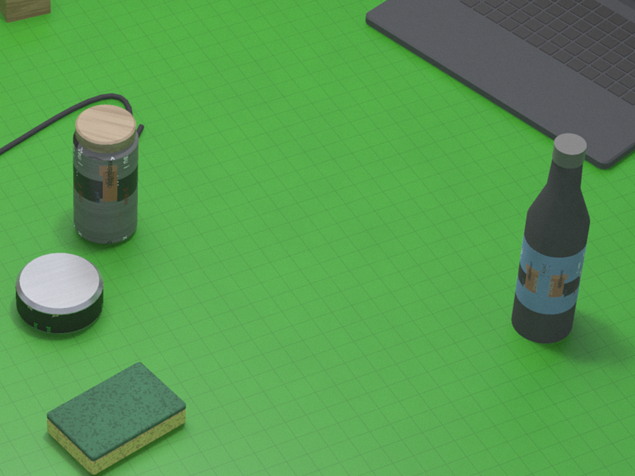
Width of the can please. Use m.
~0.08 meters
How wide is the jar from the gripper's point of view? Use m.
~0.06 meters
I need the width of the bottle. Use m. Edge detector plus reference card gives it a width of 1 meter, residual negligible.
It looks closer to 0.06 meters, so I'd double-check that 1 meter.
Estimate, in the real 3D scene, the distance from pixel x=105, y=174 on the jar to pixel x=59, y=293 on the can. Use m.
~0.13 meters
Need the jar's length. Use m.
~0.14 meters
